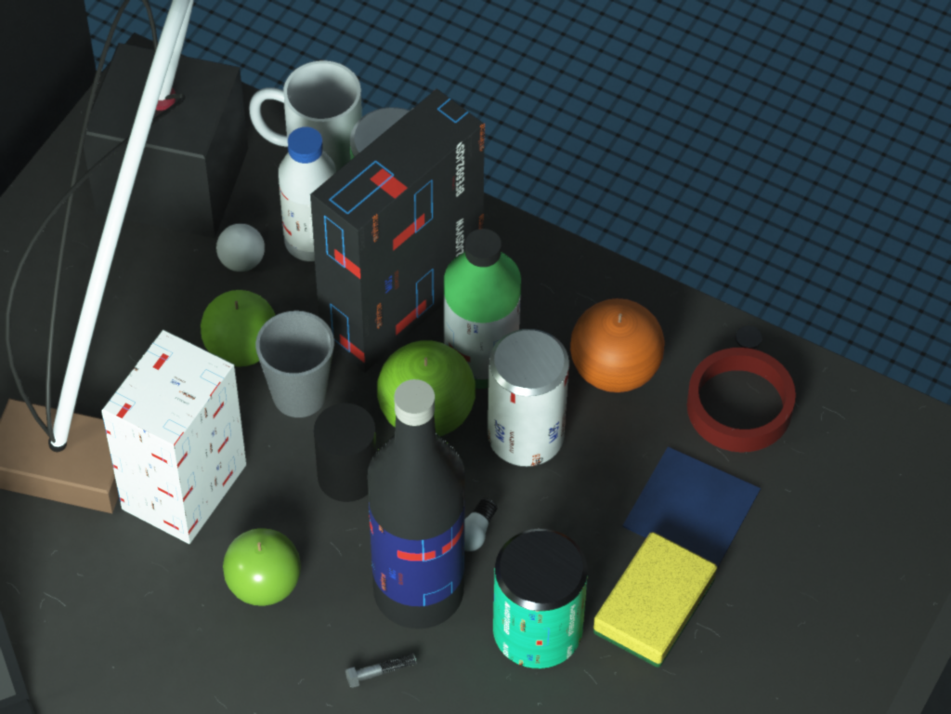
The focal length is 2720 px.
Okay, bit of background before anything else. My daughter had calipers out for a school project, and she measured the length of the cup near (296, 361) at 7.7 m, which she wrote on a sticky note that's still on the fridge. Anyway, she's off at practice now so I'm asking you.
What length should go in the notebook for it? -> About 0.09 m, going by the photo. Is 7.7 m a typo?
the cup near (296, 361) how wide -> 0.06 m
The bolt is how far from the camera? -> 2.22 m
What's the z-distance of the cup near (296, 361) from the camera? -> 2.38 m
